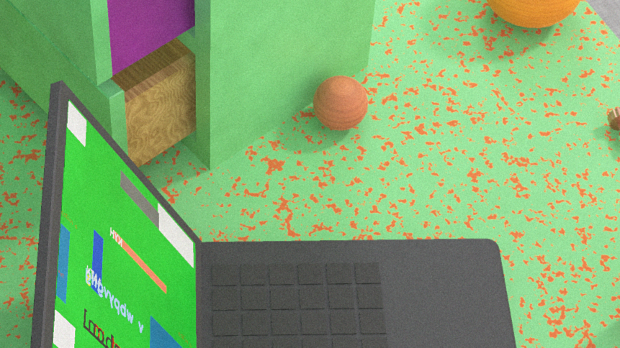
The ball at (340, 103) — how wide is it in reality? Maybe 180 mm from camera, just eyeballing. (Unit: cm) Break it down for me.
Depth ≈ 106.6 cm
Endpoints: (313, 103), (367, 103)
Apparent size = 367 − 313 = 54 px
Focal length ≈ 1490 px
True size = depth × apparent size / focal length = 106.6 × 54 / 1490 = 3.9 cm
